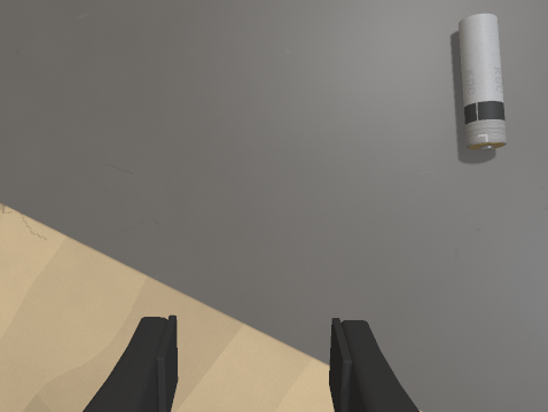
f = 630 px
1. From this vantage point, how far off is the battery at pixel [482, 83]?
239 mm
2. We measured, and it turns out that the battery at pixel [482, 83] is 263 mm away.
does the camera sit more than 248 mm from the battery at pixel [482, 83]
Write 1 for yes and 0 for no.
1
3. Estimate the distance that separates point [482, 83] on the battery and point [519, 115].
27 mm
